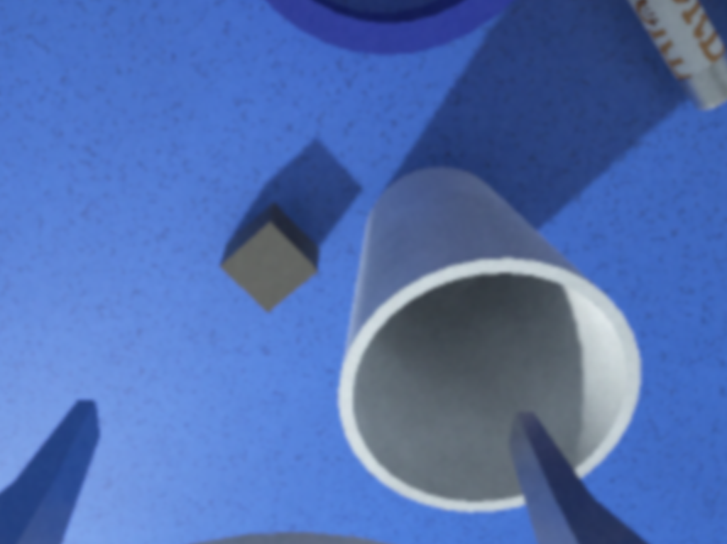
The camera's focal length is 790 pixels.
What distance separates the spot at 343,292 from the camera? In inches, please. The camera depth at the spot at 343,292 is 10.9 in.
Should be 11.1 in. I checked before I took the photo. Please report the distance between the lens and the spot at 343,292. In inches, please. Seen from the camera, the spot at 343,292 lies at a depth of 11.1 in.
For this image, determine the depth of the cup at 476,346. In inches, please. The depth of the cup at 476,346 is 9.9 in.
